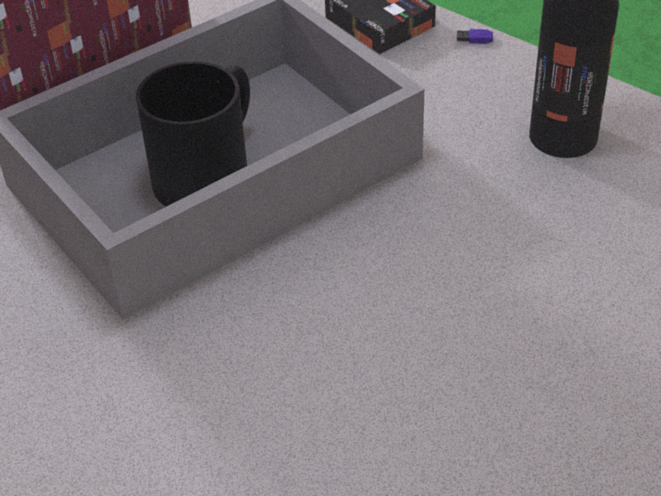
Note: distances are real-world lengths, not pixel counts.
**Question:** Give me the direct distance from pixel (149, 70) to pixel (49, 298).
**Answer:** ~0.231 meters

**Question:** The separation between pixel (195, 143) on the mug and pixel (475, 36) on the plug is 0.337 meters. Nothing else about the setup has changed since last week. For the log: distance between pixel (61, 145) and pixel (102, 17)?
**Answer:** It comes to 0.112 meters.

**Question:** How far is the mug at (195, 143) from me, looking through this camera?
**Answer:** It's 0.919 meters away.

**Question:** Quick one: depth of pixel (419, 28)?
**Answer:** The camera is 1.137 meters from pixel (419, 28).

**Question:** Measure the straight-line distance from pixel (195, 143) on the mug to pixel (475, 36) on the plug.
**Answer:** Using the given value, 0.337 meters.

